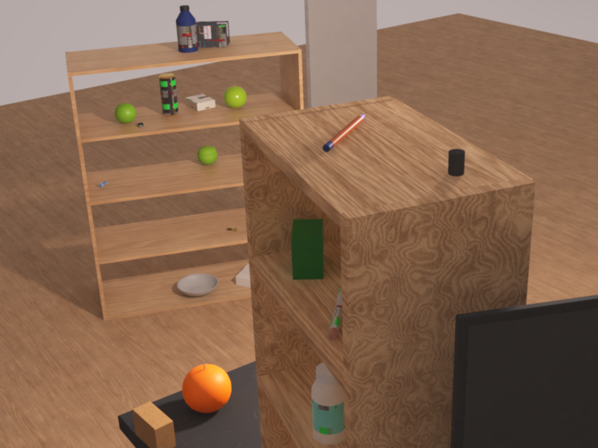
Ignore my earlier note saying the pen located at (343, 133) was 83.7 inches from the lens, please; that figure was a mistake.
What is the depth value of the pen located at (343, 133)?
roughly 40.7 inches
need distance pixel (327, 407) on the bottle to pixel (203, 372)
roughly 17.4 inches
